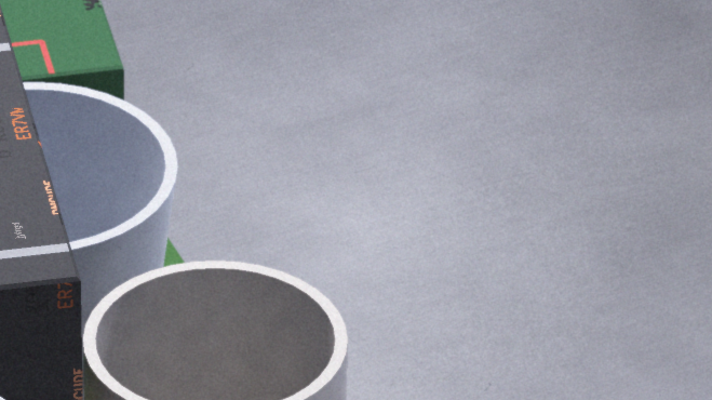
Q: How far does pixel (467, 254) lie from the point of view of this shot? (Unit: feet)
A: Close to 5.4 feet.
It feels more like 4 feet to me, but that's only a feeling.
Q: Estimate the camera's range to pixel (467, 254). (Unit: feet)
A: It's about 5.4 feet away.
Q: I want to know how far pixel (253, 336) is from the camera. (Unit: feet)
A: Close to 4.8 feet.
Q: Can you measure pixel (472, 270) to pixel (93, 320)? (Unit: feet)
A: Estimated: 0.7 feet.
